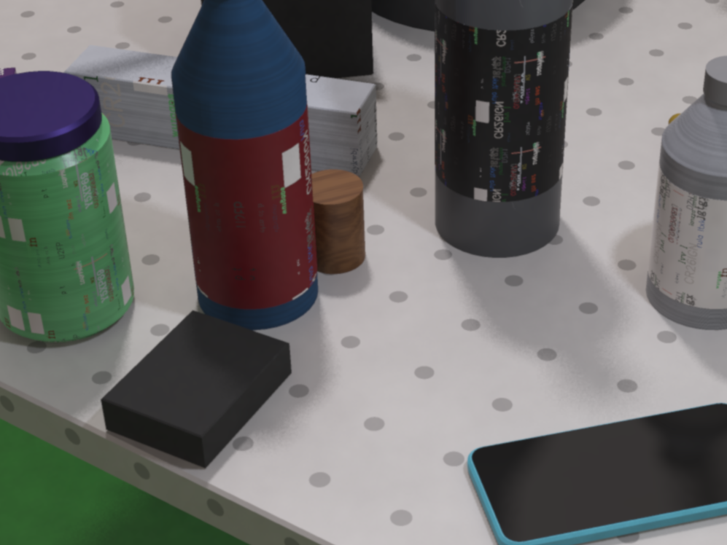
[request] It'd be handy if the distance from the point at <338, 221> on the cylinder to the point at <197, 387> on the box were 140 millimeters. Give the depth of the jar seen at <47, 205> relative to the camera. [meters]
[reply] 0.785 m
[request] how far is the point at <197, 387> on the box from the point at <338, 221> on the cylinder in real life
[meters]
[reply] 0.144 m
